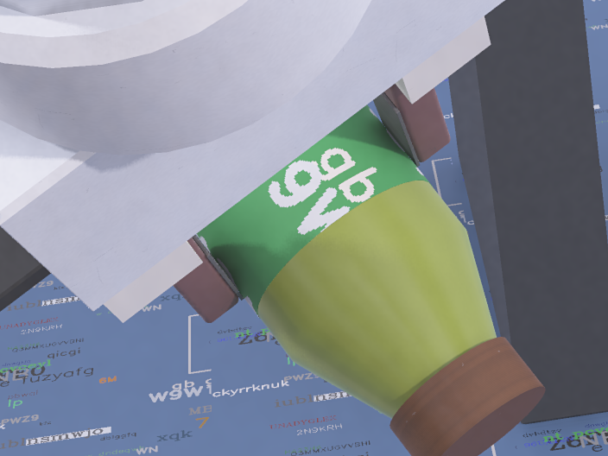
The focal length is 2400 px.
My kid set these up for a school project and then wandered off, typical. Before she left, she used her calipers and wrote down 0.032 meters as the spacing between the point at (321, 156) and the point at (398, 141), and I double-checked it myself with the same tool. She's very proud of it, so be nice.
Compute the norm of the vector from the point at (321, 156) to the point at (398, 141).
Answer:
0.032 meters
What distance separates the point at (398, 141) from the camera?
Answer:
About 0.678 meters
